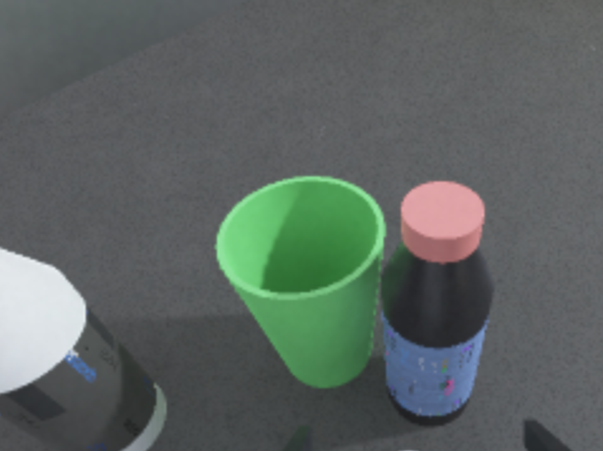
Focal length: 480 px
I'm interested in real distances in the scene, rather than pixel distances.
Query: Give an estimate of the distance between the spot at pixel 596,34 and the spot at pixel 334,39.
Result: I get 31.5 cm.
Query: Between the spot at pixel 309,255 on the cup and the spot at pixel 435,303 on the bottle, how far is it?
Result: Around 11.5 cm.
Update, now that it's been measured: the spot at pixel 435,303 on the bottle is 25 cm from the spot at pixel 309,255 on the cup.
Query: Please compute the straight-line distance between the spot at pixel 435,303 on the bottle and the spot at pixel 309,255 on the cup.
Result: It comes to 25 cm.
